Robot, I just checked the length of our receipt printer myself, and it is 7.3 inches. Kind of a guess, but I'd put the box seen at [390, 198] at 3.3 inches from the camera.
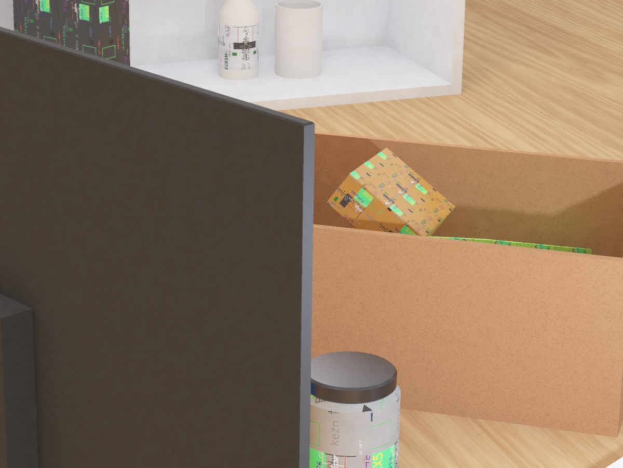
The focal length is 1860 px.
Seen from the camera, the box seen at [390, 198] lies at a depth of 70.6 inches.
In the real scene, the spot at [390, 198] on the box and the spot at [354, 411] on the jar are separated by 12.2 inches, point to point.
